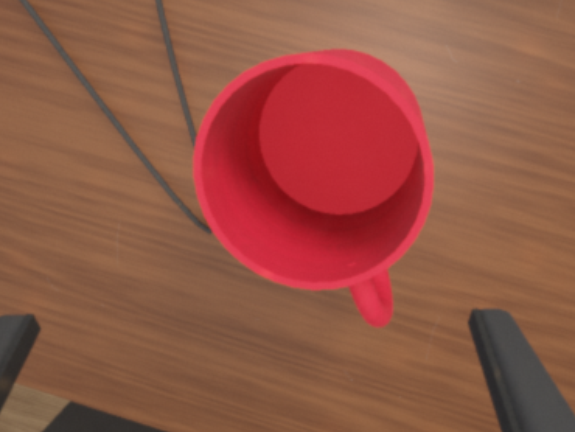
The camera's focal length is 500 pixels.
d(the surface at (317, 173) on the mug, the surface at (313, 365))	12.1 cm.
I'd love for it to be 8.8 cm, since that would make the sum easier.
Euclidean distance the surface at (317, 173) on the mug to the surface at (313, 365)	12.1 cm.
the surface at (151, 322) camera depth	32 cm.
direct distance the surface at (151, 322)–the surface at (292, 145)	14.7 cm.
